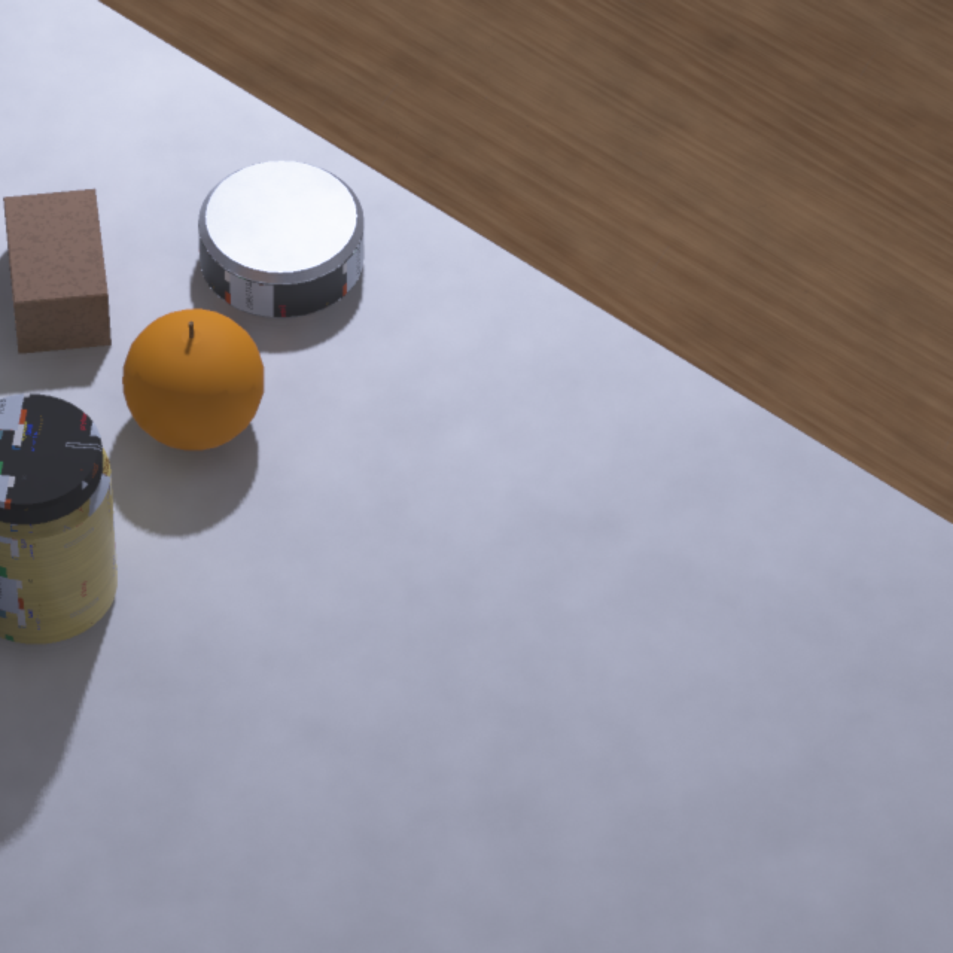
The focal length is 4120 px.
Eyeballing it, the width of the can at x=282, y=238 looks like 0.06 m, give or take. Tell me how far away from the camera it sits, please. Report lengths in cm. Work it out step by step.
True span: about 8.4 cm
Endpoints: (198, 239), (364, 239)
Apparent span = 364 - 198 = 166 px
Distance from the camera = focal length * true span / apparent span = 4120 * 8.4 / 166 = 208.5 cm
